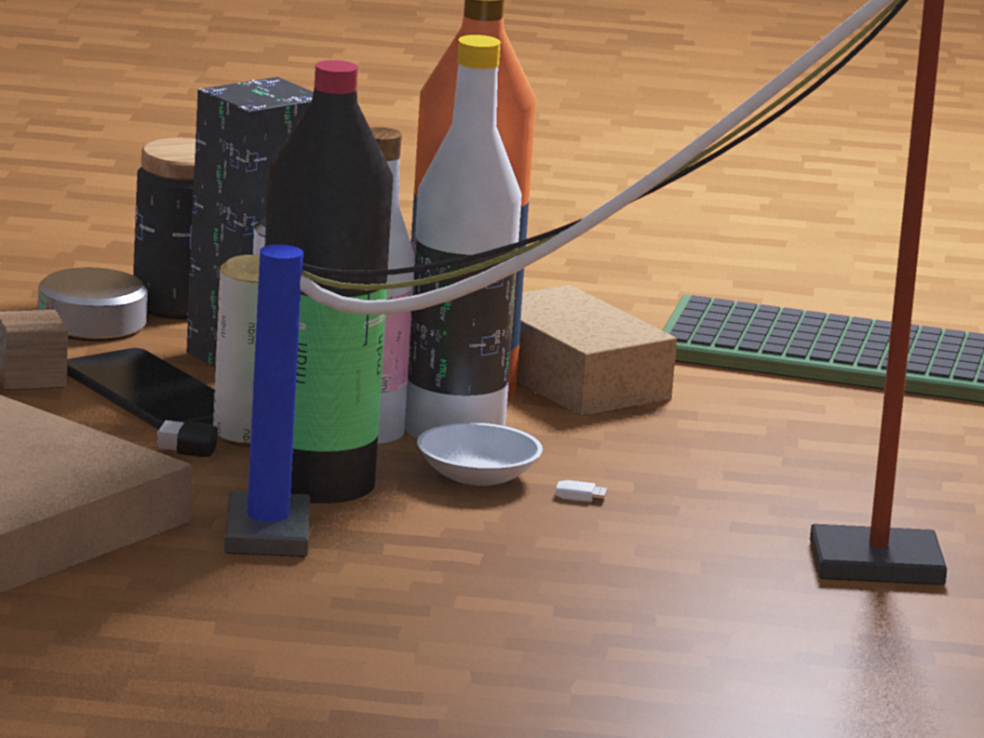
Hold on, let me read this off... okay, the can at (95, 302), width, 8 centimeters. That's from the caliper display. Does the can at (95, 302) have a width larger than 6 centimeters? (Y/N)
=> Y.
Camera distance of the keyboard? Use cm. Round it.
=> 324 centimeters.
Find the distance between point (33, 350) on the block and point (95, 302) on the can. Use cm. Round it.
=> 11 centimeters.
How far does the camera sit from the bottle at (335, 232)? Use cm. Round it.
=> 286 centimeters.
